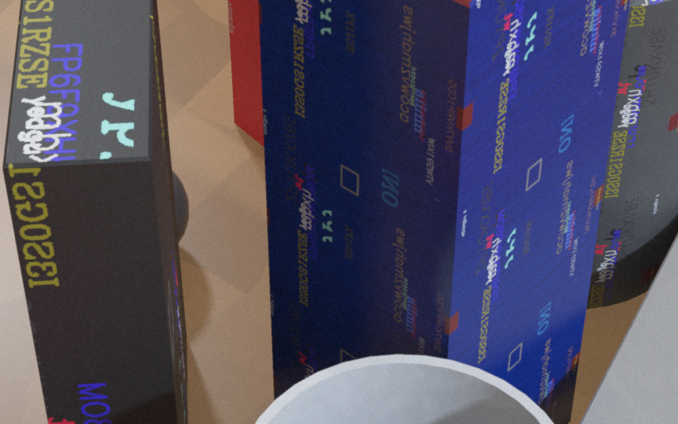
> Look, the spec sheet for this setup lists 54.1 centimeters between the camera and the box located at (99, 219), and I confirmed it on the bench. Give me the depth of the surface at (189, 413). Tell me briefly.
That's 71 centimeters.
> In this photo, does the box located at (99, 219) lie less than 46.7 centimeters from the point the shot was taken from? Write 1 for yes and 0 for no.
0
